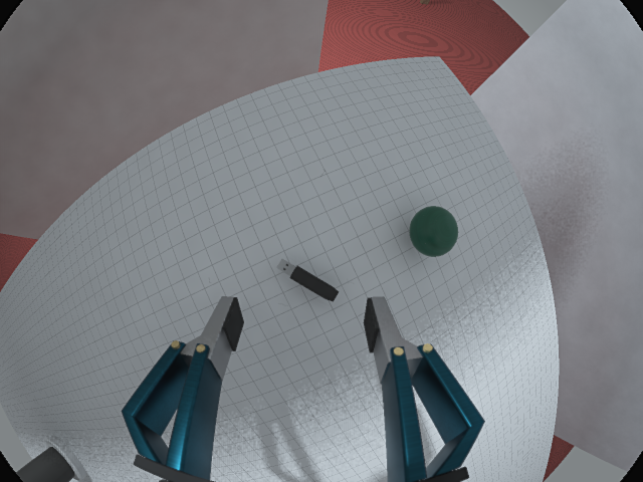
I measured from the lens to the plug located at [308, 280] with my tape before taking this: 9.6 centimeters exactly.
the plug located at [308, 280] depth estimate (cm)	9.6
